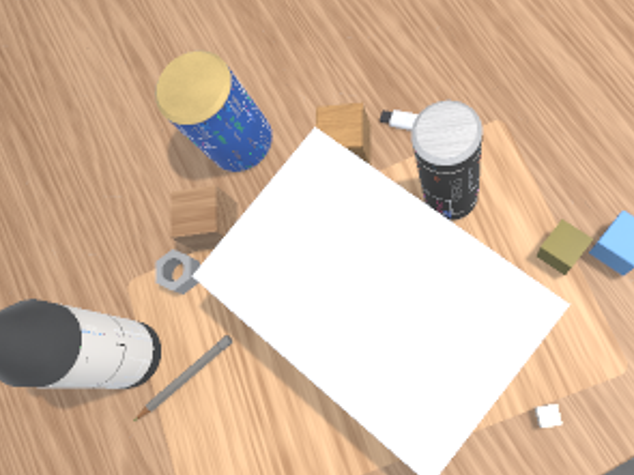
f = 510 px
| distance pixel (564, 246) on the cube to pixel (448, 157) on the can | 146 mm |
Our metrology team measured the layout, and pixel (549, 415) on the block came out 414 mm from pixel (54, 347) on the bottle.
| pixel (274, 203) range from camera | 463 mm |
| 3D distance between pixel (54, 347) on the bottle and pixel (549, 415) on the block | 414 mm |
